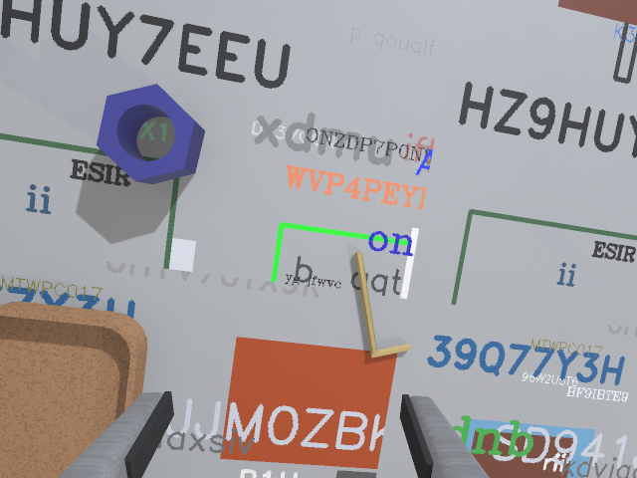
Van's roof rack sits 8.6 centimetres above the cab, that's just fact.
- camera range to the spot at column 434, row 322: 16.2 centimetres
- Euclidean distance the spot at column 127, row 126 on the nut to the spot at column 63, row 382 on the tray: 11.2 centimetres
